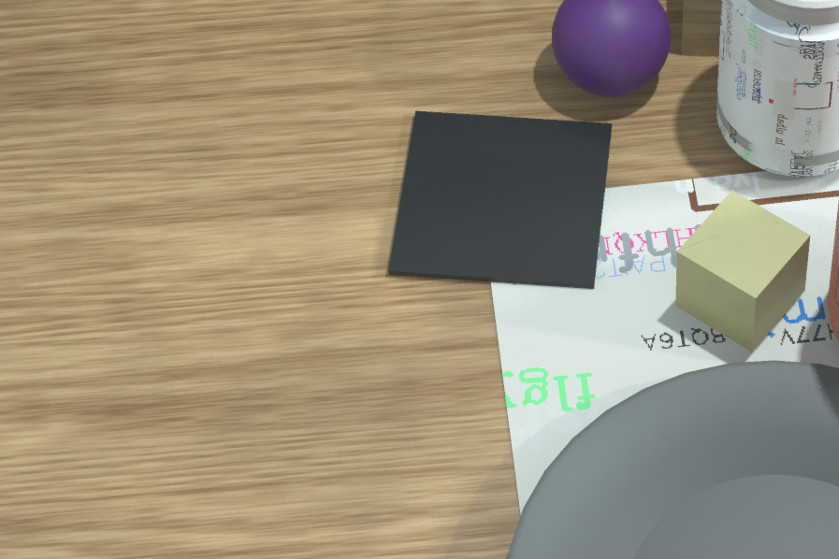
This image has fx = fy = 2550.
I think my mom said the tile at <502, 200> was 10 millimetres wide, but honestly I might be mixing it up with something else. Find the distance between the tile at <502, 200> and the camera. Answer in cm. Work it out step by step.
True span ~ 9.4 cm
Opposite edges: (401, 192), (602, 206)
Span in pixels = sqrt((602 - 401)**2 + (206 - 192)**2) = 201 px
Distance from the camera = focal length * true span / span in pixels = 2550 * 9.4 / 201 = 119.3 cm
